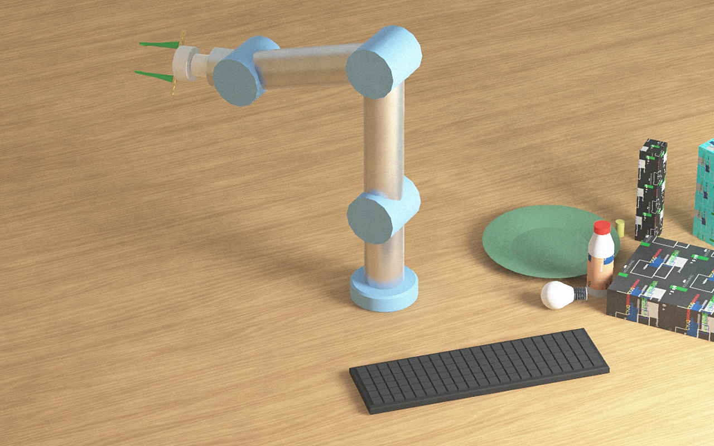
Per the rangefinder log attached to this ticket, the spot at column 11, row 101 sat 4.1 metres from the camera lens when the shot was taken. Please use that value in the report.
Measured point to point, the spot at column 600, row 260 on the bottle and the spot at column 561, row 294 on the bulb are 0.07 metres apart.
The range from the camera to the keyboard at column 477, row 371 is 3.46 metres.
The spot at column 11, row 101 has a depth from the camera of 4.1 metres.
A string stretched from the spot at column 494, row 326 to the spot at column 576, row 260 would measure 0.2 metres.
